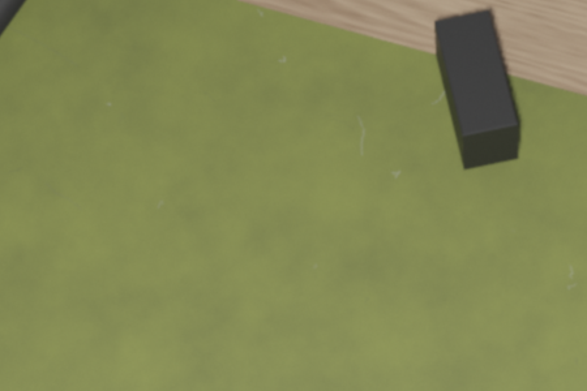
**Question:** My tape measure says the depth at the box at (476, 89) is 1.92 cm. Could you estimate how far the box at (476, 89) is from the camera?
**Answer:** It looks closer to 1.92 m, so I'd double-check that 1.92 cm.

